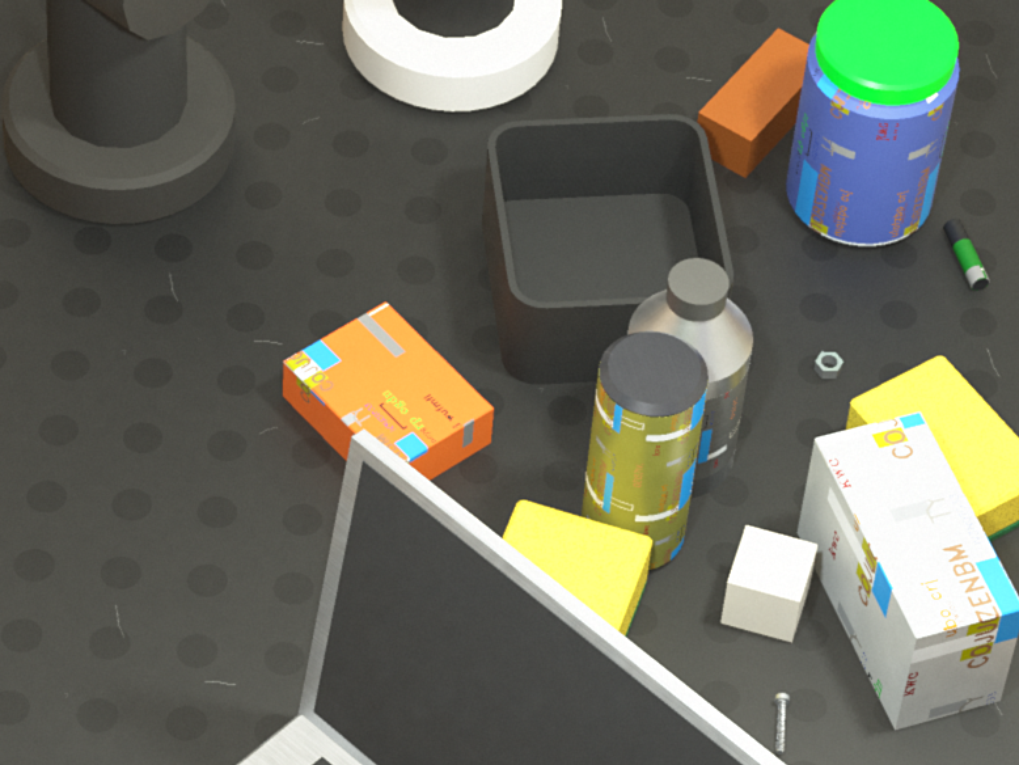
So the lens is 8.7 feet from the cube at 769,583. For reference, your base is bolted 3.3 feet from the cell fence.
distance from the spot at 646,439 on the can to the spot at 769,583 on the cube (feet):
0.5
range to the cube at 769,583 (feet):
8.7
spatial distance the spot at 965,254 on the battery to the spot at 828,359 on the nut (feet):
0.5
